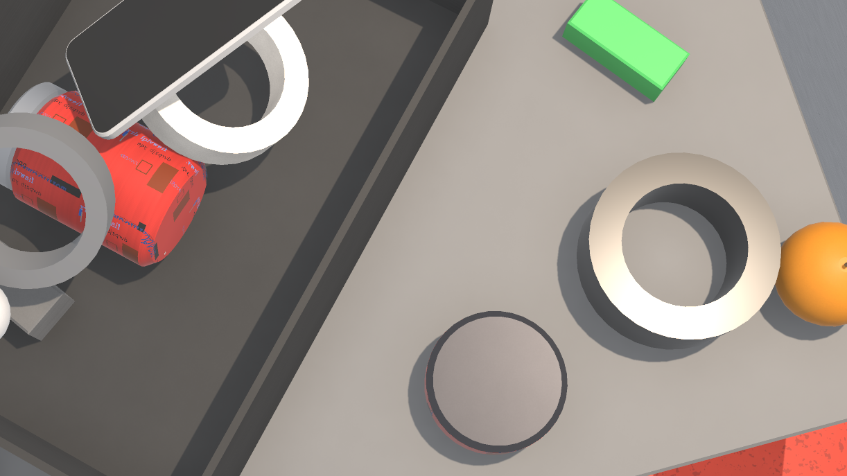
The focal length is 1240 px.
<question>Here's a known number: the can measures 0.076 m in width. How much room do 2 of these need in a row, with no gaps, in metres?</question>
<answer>0.152 m.</answer>
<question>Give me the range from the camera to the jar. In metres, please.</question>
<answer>0.649 m.</answer>
